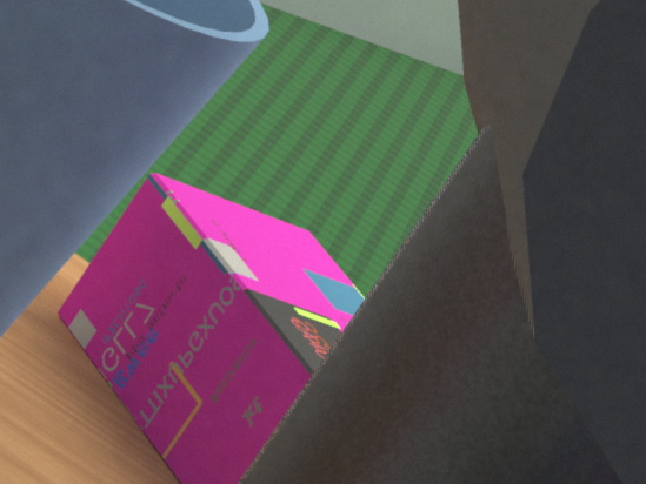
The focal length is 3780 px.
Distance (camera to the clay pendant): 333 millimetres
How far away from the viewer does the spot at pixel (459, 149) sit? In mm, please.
4184 millimetres.

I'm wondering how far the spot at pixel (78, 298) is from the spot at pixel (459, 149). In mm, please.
3378 millimetres.

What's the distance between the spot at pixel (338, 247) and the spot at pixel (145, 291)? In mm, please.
2774 millimetres.

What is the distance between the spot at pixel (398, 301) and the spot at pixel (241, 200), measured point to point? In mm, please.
3123 millimetres.

